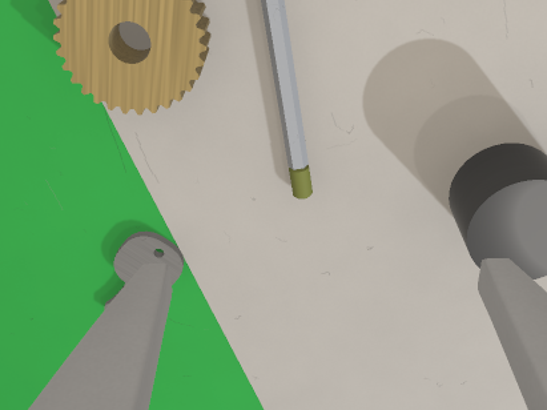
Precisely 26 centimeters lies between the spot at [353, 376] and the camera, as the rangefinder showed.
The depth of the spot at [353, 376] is 26 centimeters.
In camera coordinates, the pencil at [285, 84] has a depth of 20 centimeters.
